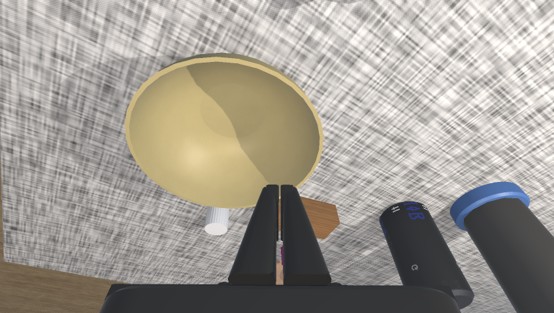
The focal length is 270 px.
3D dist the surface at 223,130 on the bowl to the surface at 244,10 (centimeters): 11.1
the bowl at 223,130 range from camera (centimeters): 27.2
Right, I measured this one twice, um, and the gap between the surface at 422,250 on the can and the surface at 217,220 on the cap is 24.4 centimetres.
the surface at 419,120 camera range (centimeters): 28.1
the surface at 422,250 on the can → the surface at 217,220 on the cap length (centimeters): 24.4
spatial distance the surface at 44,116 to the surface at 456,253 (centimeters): 61.3
